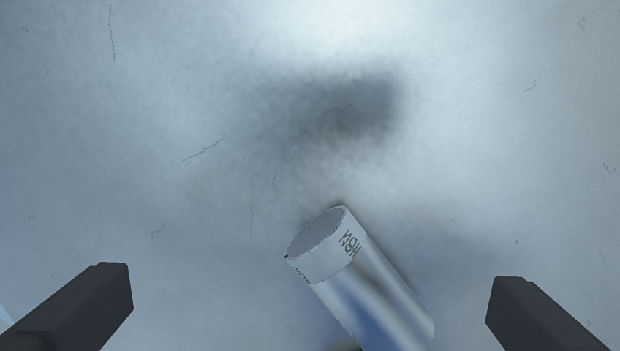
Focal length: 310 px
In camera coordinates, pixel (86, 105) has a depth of 110mm.
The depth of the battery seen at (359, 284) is 91mm.
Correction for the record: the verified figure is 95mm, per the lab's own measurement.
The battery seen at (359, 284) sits 95mm from the camera.
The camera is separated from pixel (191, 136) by 115mm.
